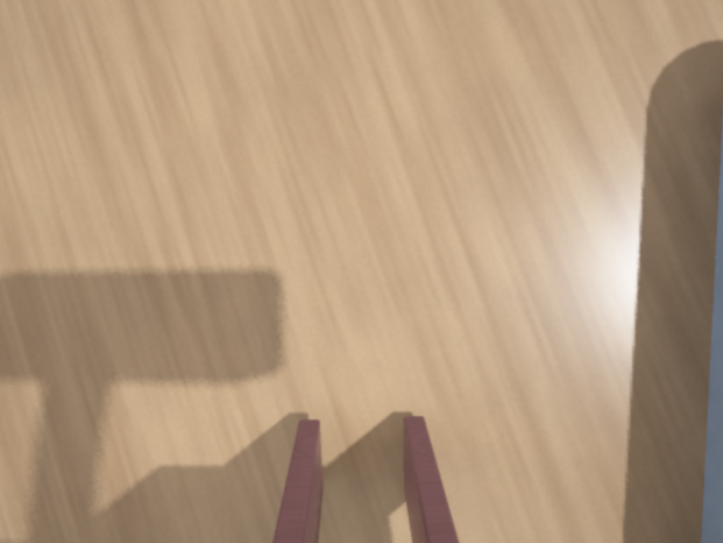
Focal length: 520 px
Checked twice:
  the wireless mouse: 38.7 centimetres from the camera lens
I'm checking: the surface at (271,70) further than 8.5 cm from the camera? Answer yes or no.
Yes.
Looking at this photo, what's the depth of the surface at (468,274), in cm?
Its depth is about 12.1 cm.
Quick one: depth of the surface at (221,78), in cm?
13.2 cm, roughly.
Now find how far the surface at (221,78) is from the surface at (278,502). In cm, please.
approx 10.5 cm
